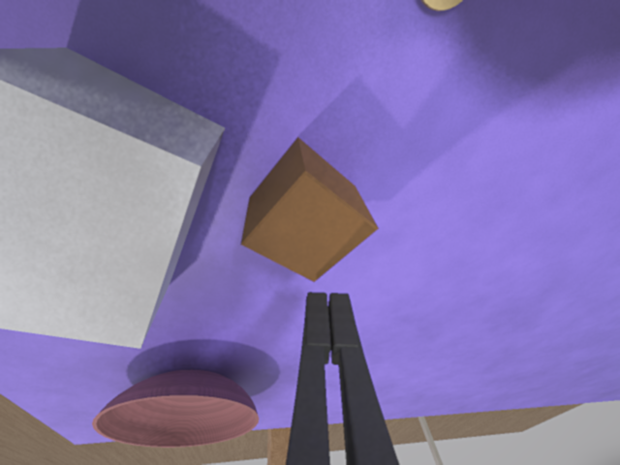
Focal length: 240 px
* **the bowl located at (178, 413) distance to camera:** 269mm
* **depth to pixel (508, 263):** 188mm
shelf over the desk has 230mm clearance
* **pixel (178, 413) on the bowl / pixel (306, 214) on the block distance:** 308mm
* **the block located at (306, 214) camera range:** 92mm
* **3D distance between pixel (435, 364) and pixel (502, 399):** 242mm
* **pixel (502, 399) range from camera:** 408mm
